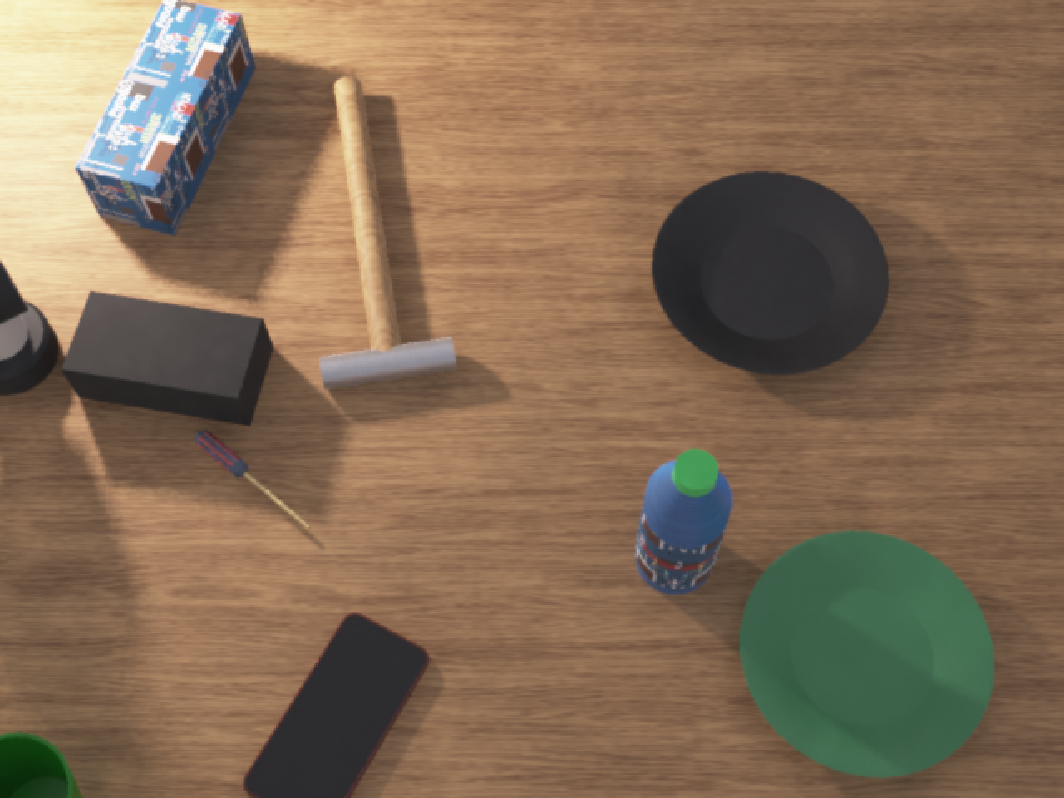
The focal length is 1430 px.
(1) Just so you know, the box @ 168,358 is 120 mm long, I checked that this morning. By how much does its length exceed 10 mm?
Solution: 110 mm.
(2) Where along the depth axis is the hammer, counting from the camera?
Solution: 935 mm.
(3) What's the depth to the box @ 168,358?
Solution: 884 mm.
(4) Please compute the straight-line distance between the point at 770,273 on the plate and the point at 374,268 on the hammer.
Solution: 262 mm.
